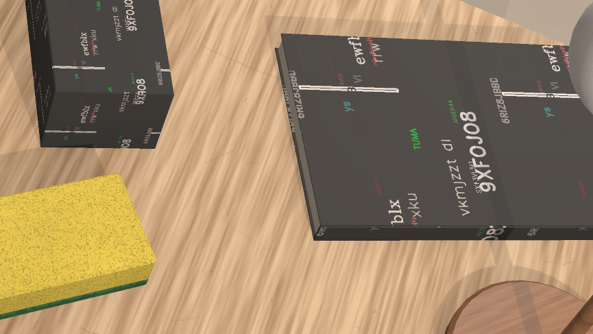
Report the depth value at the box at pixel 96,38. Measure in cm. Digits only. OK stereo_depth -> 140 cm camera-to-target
140
